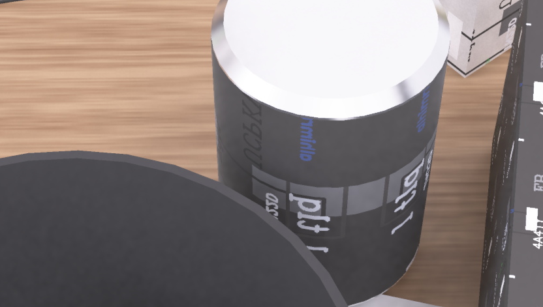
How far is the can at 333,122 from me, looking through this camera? About 36.6 centimeters
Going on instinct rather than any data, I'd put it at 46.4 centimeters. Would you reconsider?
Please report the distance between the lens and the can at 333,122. About 36.6 centimeters
